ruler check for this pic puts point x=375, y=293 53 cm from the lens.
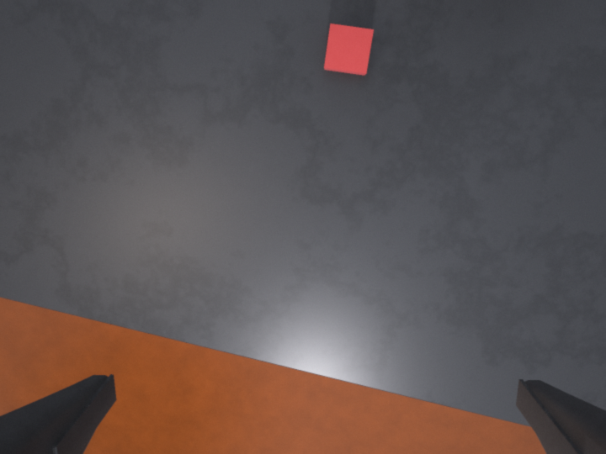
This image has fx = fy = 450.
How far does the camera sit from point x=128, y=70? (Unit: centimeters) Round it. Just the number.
48
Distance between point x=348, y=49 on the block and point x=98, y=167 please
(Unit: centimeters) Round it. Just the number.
31
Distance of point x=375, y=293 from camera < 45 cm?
No
